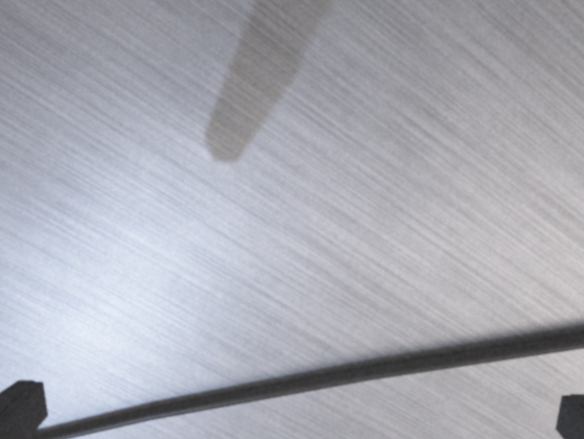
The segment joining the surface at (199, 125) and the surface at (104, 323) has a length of 0.077 m.
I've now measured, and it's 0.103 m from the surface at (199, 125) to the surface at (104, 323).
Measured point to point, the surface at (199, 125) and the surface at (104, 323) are 0.103 m apart.
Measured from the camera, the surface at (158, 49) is 0.131 m away.
